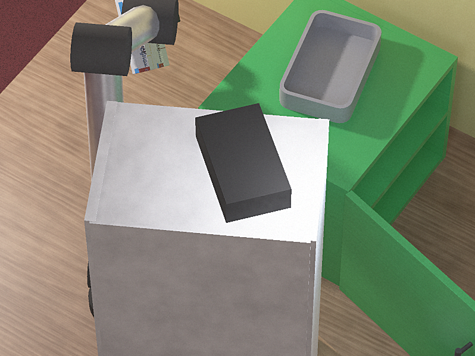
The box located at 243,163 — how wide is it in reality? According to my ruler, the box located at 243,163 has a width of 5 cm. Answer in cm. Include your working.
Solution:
Actual span ≈ 5.0 cm (your figure)
There's nothing to calculate: the width is 5.0 cm.
